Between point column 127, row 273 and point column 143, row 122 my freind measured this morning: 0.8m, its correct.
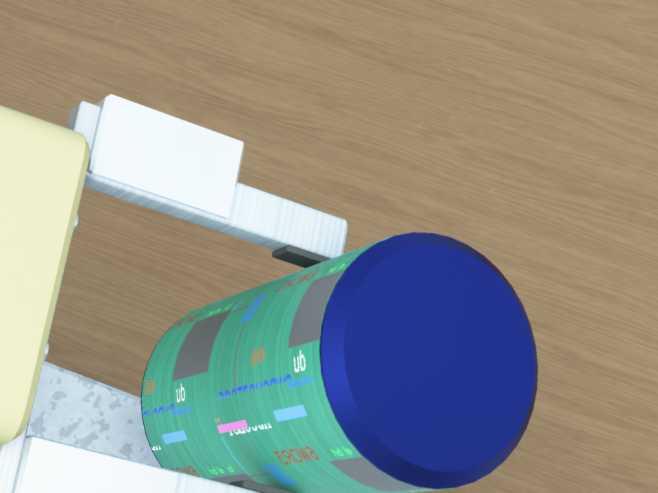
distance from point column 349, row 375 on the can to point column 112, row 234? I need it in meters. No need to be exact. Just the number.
0.86

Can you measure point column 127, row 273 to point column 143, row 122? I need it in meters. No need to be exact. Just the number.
0.8

